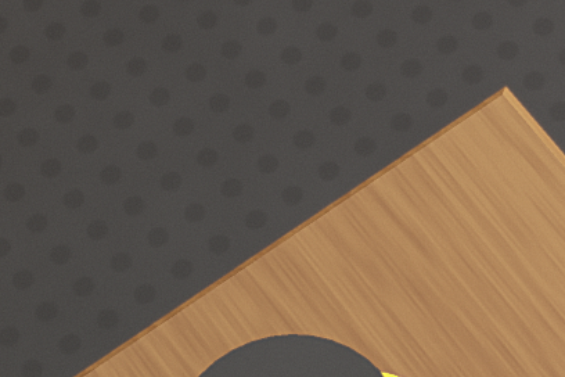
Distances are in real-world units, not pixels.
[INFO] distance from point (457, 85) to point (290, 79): 0.081 m
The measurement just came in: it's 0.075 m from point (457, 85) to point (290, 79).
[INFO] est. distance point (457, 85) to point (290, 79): 0.075 m
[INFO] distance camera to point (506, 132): 0.46 m
